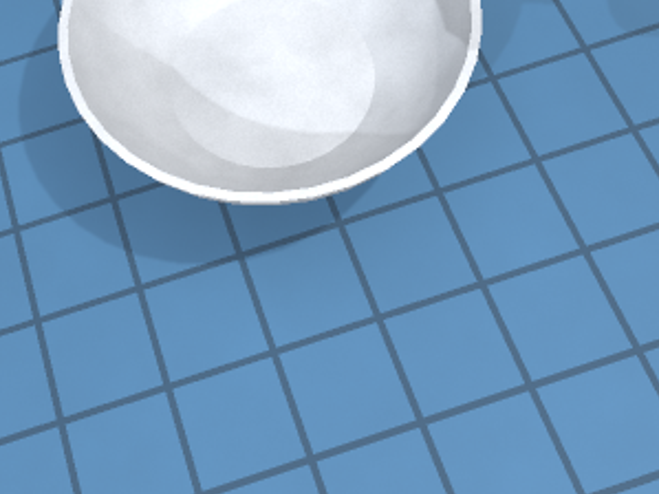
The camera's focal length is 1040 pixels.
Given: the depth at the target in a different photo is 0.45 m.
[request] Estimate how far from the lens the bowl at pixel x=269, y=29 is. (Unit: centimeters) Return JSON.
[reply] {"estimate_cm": 36.1}
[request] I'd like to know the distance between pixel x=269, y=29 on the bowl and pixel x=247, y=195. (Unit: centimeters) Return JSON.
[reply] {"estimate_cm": 9.2}
